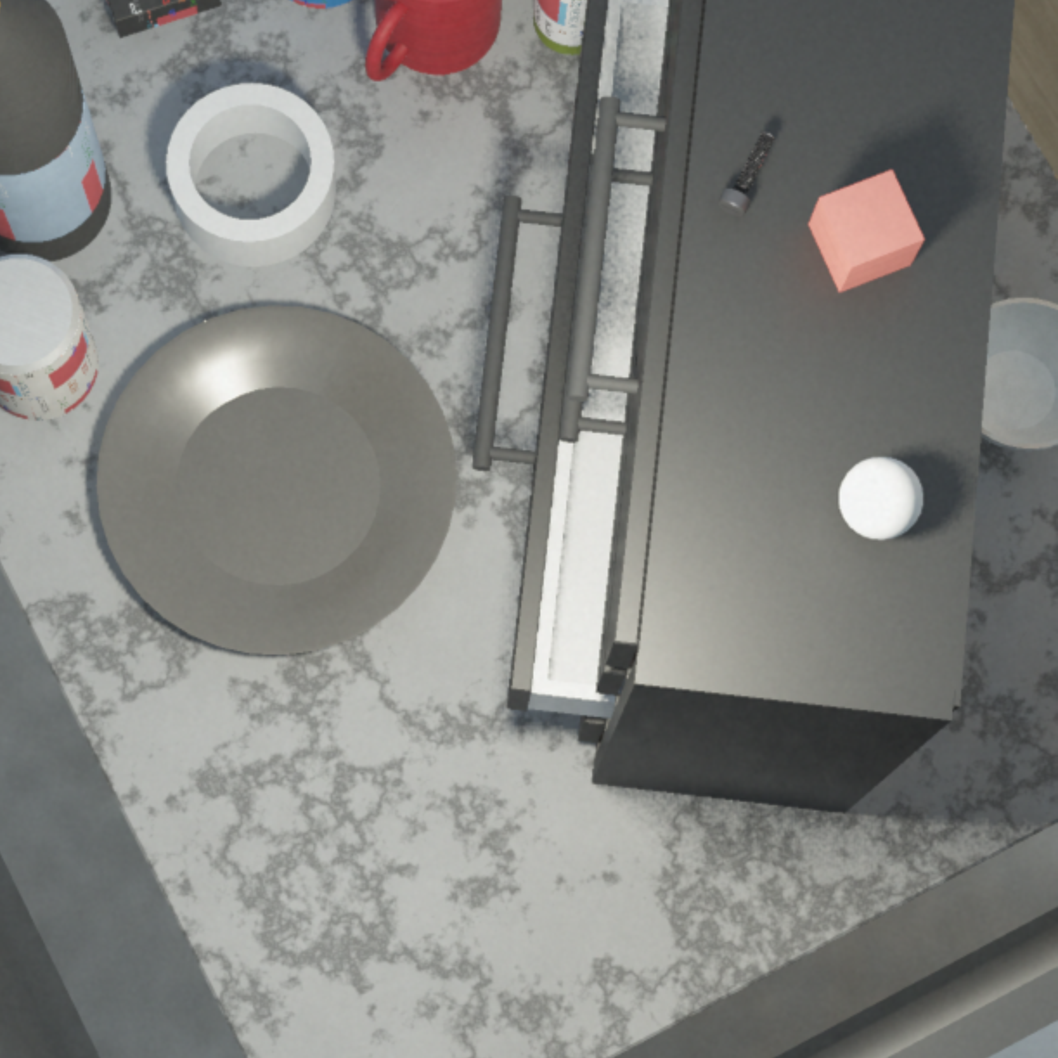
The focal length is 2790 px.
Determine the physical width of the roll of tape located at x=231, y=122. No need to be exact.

about 0.1 m

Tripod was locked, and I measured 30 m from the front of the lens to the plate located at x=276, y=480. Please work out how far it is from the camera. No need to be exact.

Roughly 1.7 m. The 30 m figure must have the wrong number or unit.

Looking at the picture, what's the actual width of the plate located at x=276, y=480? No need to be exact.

about 0.2 m

